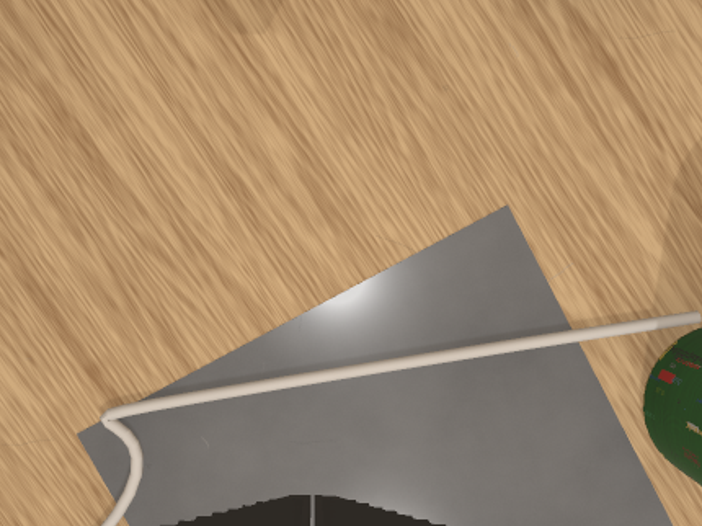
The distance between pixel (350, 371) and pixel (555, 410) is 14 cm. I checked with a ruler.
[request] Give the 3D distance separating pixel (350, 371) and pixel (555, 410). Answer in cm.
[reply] 14 centimetres
